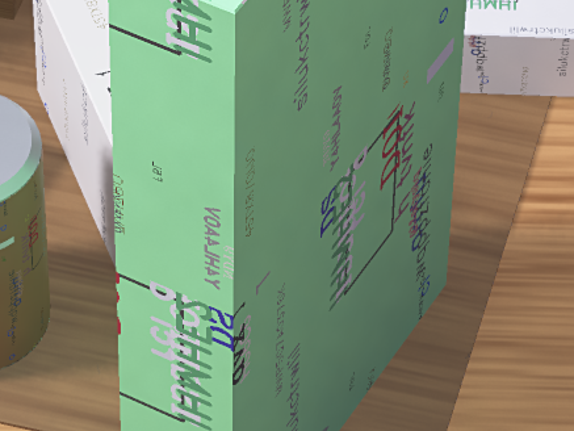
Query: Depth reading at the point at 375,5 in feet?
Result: around 4.3 feet
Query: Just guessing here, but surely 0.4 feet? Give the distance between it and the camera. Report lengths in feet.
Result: around 4.3 feet
